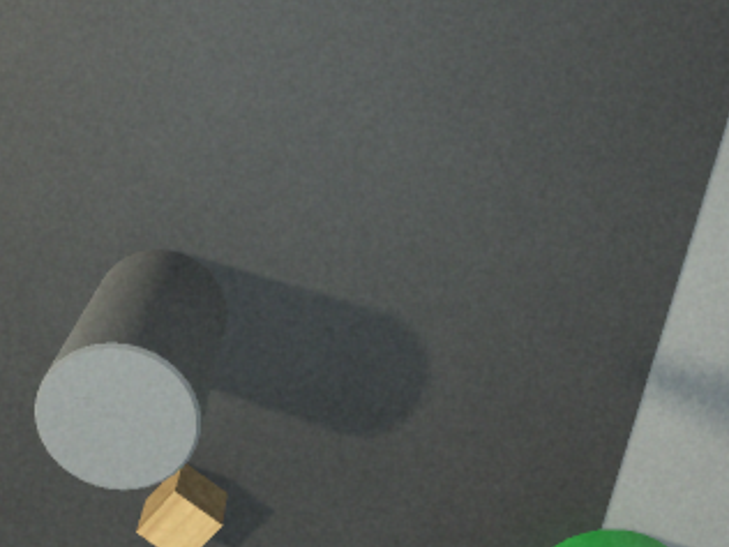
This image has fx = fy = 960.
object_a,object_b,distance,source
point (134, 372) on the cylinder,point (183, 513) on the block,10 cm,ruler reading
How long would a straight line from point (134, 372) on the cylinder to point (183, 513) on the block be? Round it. 10 cm
